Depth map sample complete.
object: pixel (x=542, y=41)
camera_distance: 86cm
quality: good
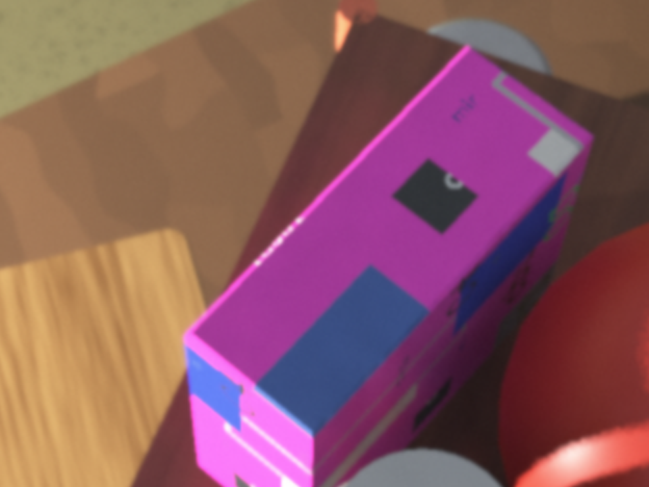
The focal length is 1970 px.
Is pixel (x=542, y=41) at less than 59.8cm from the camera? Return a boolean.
false
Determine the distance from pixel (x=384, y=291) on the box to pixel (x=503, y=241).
2.3cm
